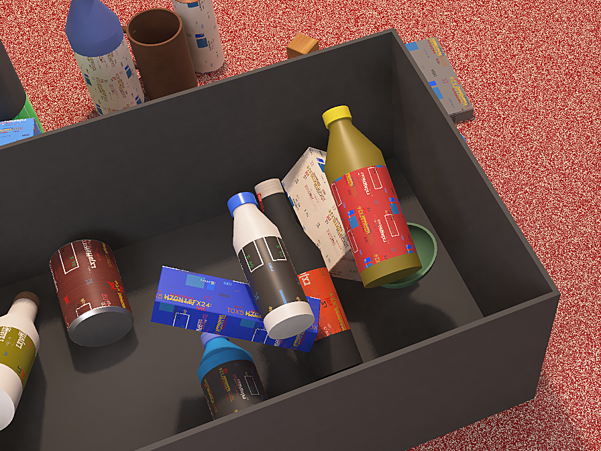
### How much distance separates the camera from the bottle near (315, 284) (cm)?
roughly 103.3cm

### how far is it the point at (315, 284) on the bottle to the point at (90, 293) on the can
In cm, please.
roughly 25.7cm

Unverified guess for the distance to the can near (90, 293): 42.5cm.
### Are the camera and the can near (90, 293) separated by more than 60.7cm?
yes

